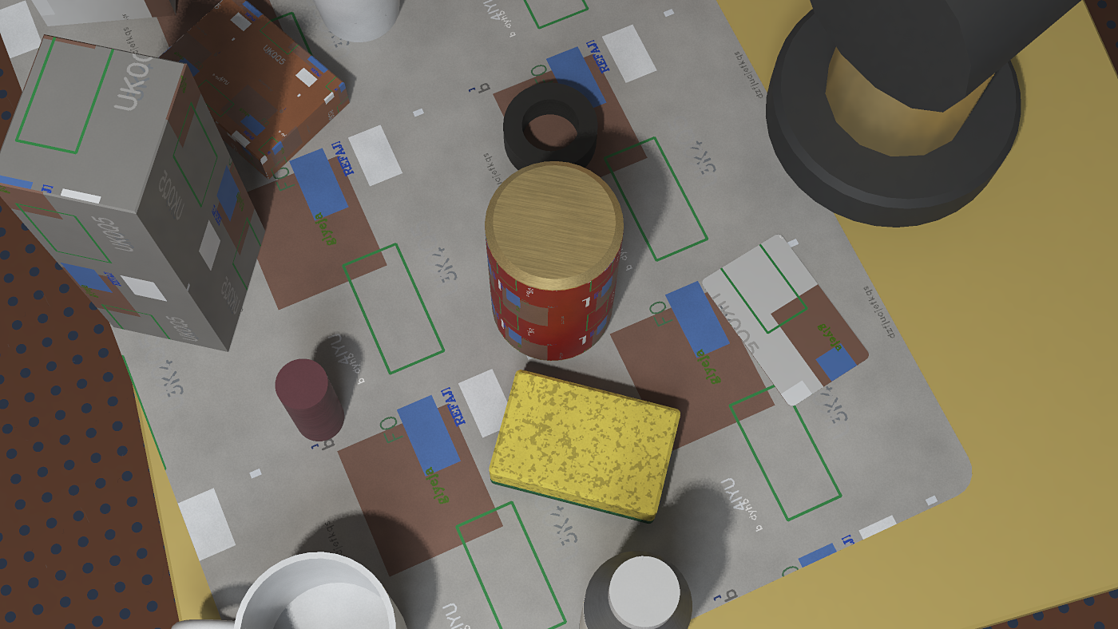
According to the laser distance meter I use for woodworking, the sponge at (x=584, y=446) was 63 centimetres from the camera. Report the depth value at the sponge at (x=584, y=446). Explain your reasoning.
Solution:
Distance = 63.0 cm (your figure)
Answer: 63.0 cm
